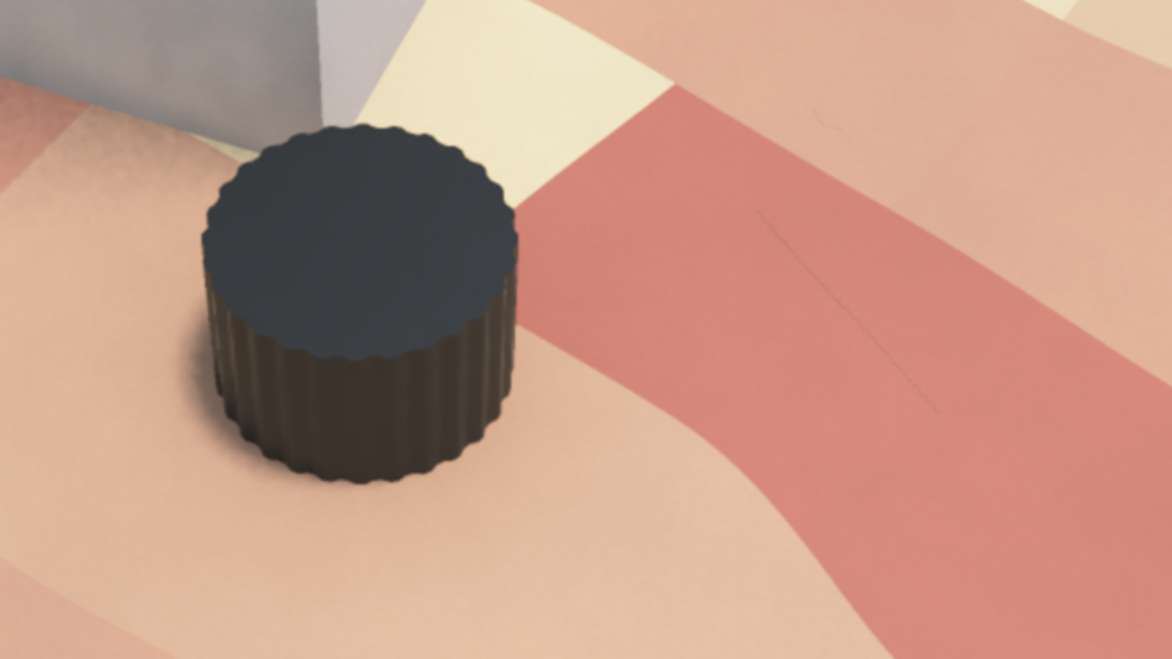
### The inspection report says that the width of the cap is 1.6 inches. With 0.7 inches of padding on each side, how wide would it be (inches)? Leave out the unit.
3

